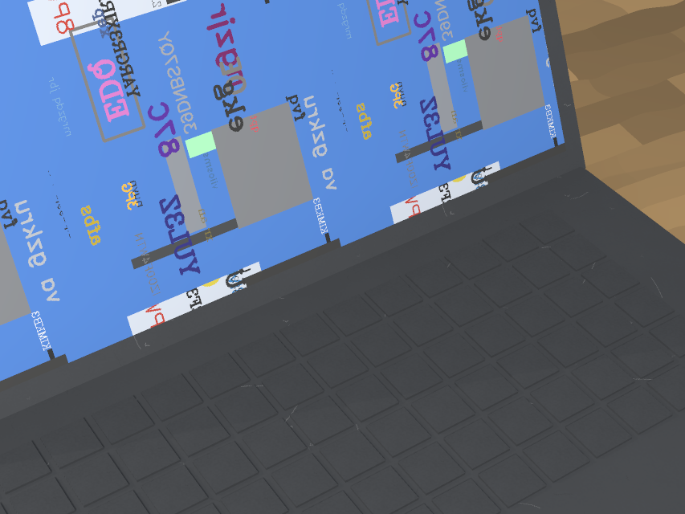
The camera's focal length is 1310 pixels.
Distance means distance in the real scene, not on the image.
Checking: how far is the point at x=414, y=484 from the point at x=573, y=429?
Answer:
6 centimeters.
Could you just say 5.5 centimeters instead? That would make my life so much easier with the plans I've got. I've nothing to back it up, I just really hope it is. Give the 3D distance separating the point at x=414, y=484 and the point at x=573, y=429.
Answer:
6 centimeters.
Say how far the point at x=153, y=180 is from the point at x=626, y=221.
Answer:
19.6 centimeters.
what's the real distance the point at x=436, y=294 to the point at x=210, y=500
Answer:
12.6 centimeters.
